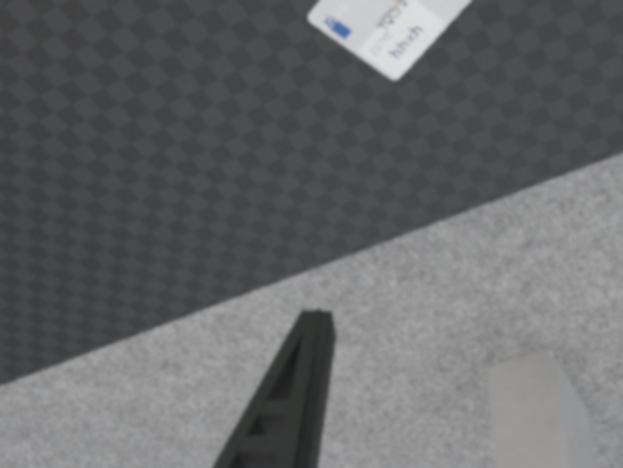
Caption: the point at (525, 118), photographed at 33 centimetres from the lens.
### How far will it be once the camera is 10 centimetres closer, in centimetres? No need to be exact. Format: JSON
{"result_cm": 23}

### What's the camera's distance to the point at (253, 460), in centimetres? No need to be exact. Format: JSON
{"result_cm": 10}

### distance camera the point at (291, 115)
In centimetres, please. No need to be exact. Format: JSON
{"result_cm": 34}

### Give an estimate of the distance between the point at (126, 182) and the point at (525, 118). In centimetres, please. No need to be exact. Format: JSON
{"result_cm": 19}

